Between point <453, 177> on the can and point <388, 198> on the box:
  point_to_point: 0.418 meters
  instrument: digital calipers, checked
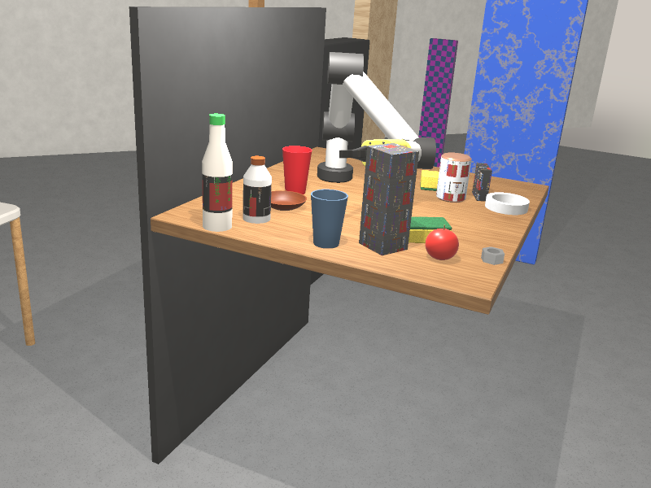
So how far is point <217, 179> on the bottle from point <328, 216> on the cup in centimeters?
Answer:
23.4
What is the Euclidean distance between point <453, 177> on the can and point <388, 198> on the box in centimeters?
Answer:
41.8
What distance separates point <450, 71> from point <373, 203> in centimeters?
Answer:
271.6
